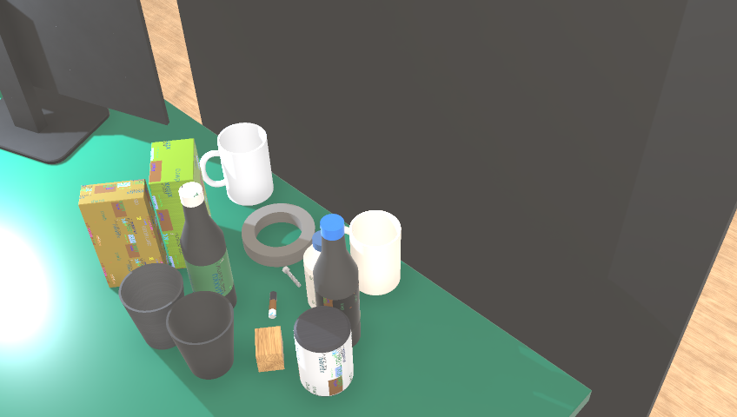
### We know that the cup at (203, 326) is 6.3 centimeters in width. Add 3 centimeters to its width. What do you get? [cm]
9.3

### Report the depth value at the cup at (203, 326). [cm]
83.1

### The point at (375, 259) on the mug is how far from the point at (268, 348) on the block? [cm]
14

